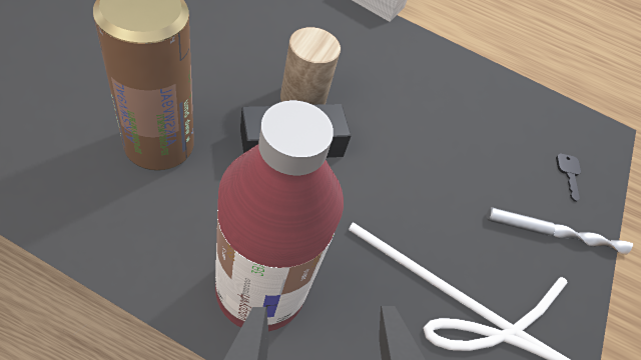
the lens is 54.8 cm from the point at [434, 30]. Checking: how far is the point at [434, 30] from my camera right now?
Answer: 54.8 cm
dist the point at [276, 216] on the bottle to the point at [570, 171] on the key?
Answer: ~34.4 cm
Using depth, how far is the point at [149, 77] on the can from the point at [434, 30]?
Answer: ~34.8 cm
